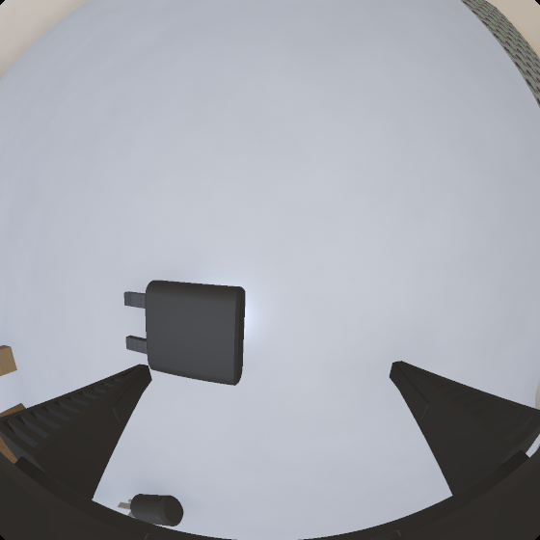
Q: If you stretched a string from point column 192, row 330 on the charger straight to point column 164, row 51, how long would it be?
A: 7.4 in
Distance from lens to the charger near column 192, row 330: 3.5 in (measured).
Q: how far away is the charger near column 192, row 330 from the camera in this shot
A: 3.5 in
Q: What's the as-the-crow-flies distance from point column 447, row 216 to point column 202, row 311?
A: 5 in
